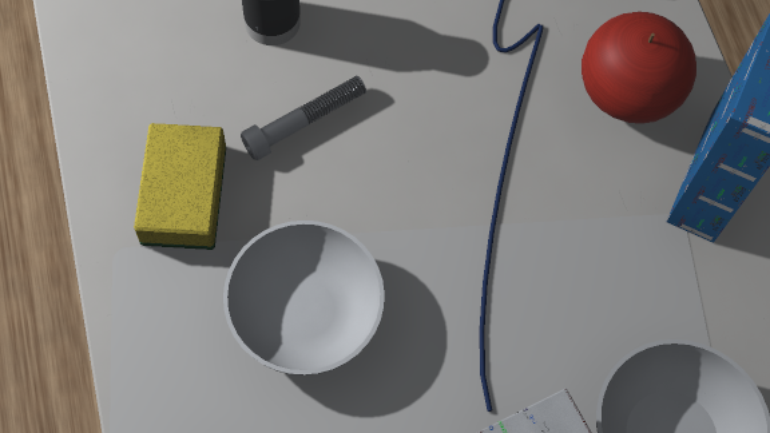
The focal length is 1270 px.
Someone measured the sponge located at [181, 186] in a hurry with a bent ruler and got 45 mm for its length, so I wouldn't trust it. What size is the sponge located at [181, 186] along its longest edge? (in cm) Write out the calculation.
Distance ≈ 92.2 cm
Edges: (173, 246), (187, 126)
Size in the image = √((187 - 173)² + (246 - 126)²) = 121 px
True size = distance · size in the image / focal length = 92.2 · 121 / 1270 = 8.8 cm
